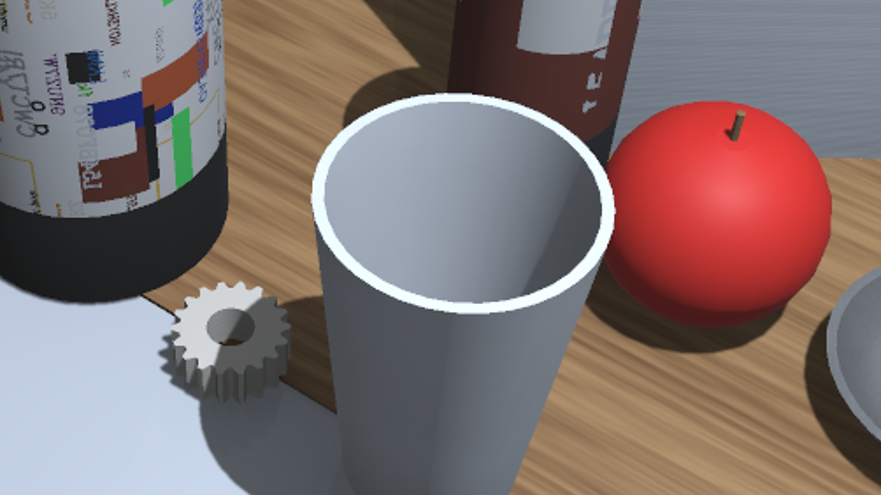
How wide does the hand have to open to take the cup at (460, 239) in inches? ~2.6 inches
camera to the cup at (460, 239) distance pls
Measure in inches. ~17.2 inches
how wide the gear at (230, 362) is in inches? ~1.4 inches
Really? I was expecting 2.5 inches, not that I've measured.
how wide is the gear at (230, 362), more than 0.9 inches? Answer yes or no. yes
